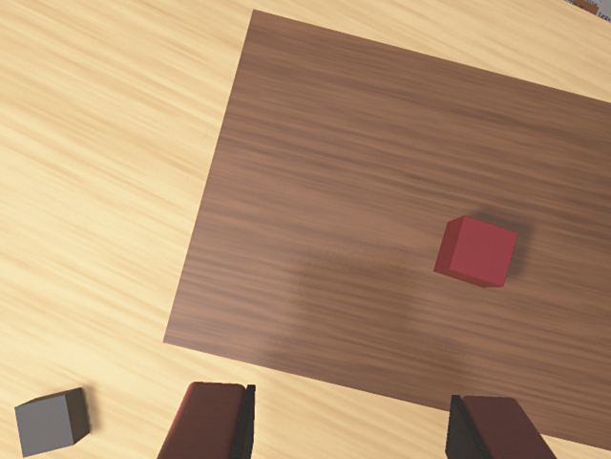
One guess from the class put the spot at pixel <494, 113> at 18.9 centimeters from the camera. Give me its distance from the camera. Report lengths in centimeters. About 38.4 centimeters from the camera.
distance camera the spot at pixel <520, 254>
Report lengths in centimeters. Close to 37.4 centimeters.
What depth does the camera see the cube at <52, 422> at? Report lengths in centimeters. The depth is 31.6 centimeters.
